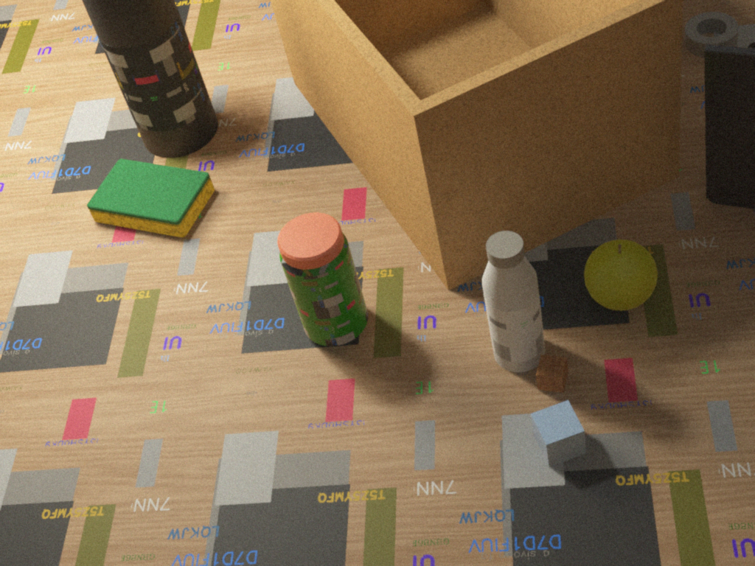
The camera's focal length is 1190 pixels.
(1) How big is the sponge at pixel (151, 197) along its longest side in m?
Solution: 0.12 m
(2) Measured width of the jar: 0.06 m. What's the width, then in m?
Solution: 0.06 m
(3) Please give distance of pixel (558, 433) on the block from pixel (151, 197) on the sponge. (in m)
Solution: 0.524 m
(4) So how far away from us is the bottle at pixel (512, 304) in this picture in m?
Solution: 0.98 m
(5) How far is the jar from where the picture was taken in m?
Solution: 1.03 m
